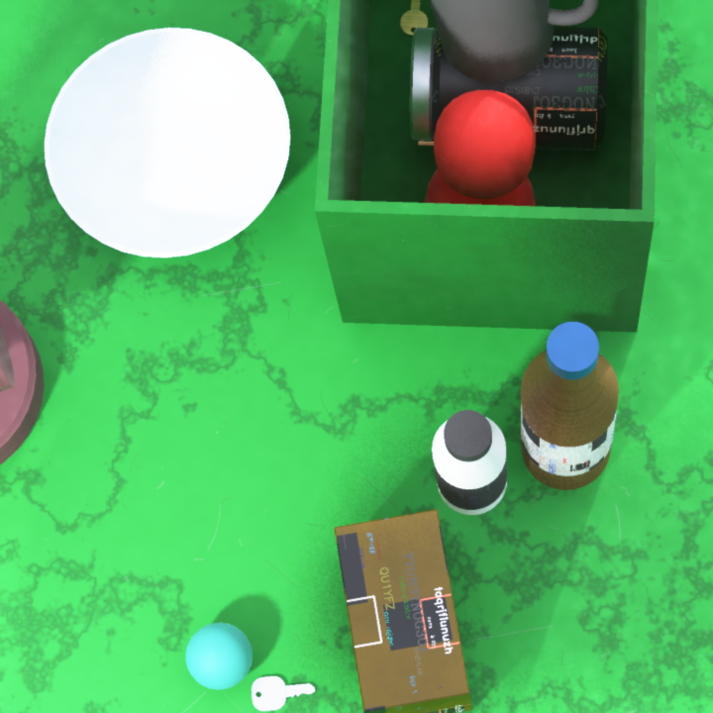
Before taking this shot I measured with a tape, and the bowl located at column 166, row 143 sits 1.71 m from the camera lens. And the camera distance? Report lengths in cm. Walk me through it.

Depth = 171.0 cm (given)
So the depth is 171.0 cm.
